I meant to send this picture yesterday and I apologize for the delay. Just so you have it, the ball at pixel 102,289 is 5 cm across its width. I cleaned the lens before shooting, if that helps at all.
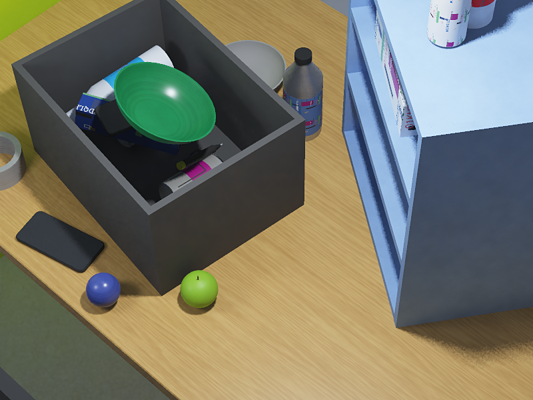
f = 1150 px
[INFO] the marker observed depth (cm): 177
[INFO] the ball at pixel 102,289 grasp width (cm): 5
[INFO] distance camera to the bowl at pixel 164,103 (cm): 175
